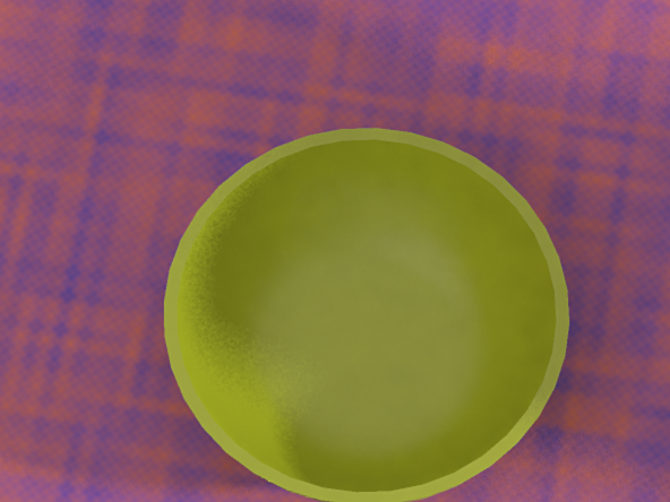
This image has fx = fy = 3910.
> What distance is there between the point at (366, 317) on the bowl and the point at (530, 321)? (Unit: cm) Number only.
4.1
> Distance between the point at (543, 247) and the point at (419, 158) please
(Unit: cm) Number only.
3.8
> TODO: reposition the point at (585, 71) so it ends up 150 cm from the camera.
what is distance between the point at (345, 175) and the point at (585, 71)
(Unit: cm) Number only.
7.2
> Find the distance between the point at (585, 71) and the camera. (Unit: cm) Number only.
95.5
